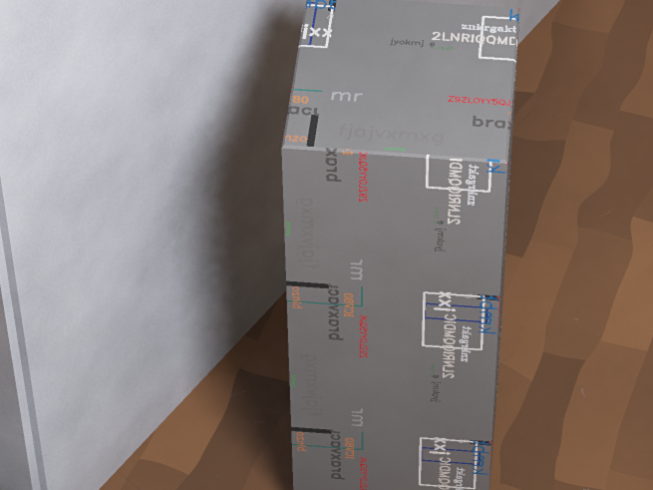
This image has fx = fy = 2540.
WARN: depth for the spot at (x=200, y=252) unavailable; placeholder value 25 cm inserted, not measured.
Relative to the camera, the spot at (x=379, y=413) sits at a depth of 90 cm.
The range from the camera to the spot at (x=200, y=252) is 95 cm.
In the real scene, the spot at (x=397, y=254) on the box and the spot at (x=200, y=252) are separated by 13 cm, point to point.
